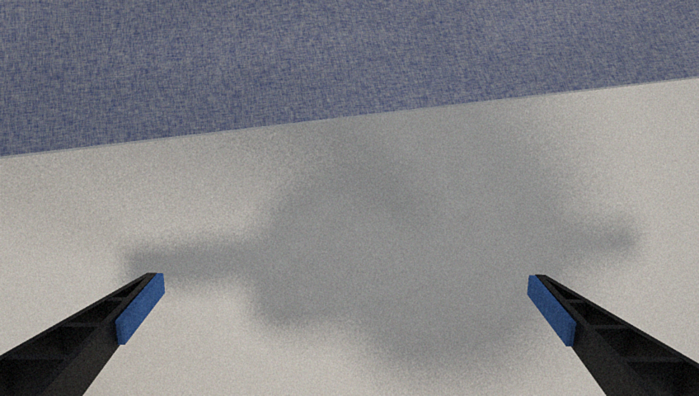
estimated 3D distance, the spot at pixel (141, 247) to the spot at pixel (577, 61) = 135cm
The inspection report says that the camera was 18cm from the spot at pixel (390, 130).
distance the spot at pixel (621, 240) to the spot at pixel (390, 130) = 9cm
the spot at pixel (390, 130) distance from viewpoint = 18cm
